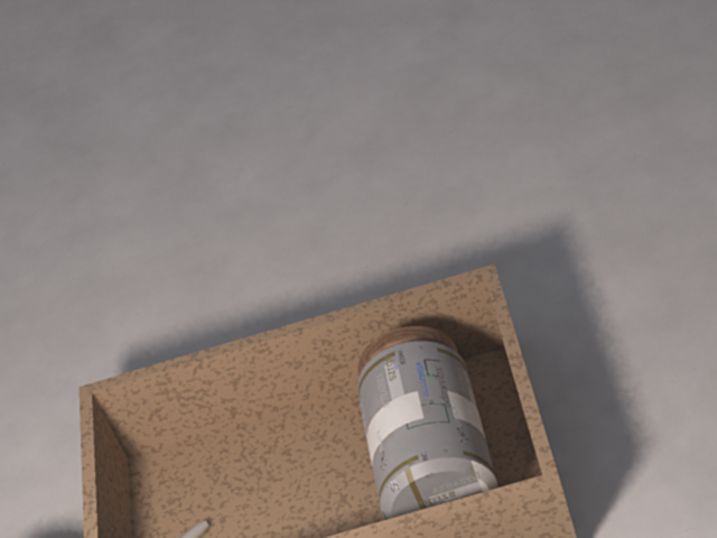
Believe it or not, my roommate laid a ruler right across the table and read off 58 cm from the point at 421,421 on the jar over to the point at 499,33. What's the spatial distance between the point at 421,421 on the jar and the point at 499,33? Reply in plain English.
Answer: It comes to 58 cm.
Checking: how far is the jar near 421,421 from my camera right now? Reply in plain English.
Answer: The camera is 128 cm from the jar near 421,421.
